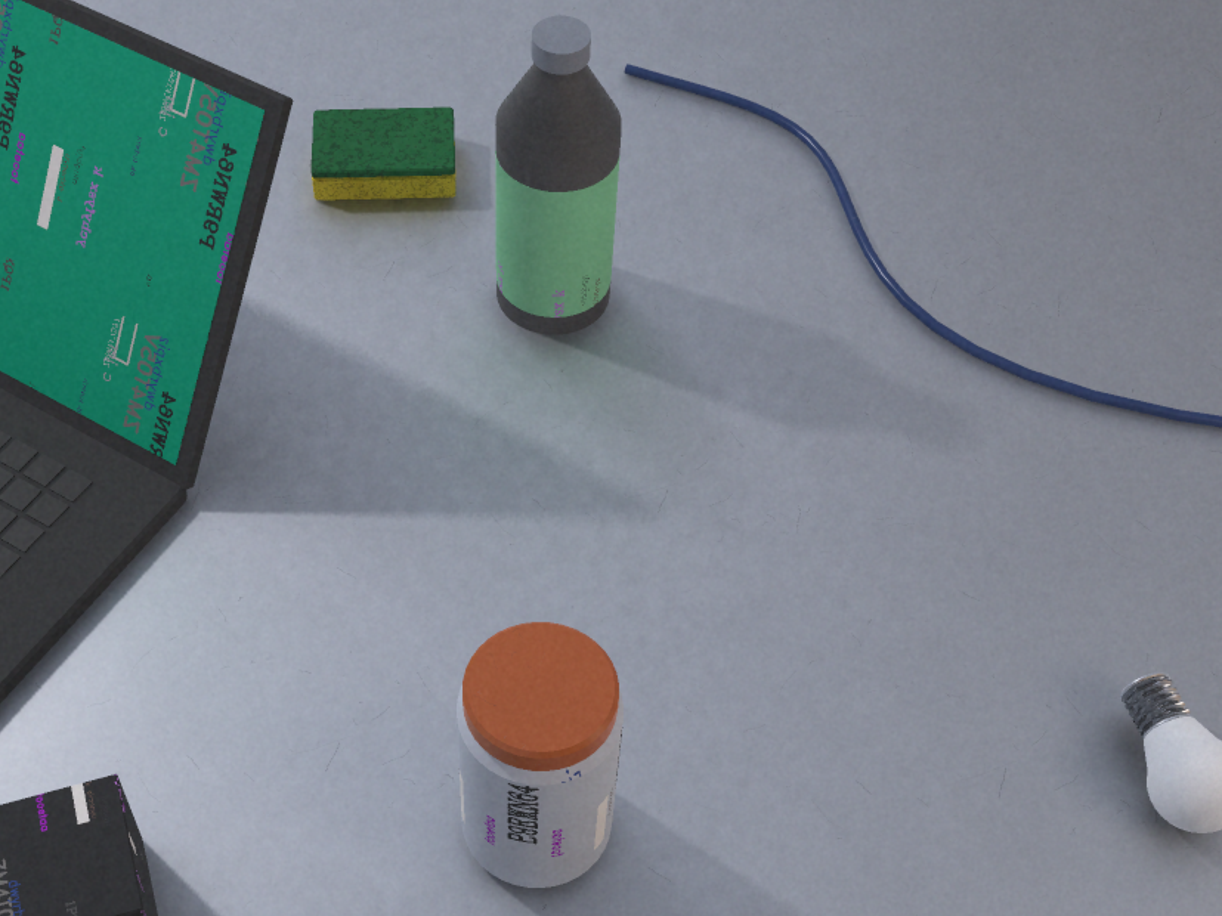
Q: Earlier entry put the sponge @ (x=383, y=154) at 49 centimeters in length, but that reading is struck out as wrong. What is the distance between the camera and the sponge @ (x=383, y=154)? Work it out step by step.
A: True span ≈ 8.6 cm
Endpoints: (312, 155), (453, 152)
Span in the image = √((453 - 312)² + (155 - 152)²) = 141 px
Focal length ≈ 1730 px
Depth = focal length · true span / span in the image = 1730 · 8.6 / 141 = 105.5 cm
